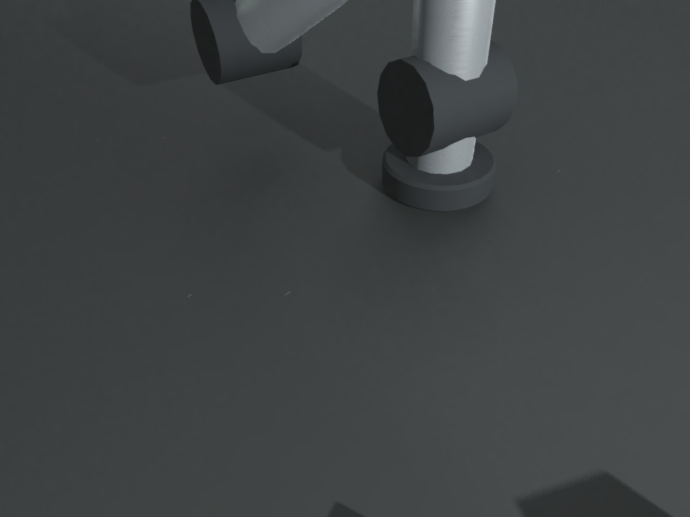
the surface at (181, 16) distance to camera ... 1187 mm
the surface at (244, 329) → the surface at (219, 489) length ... 142 mm
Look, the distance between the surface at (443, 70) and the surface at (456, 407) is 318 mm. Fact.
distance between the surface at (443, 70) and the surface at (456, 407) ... 318 mm
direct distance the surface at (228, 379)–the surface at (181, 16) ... 1068 mm
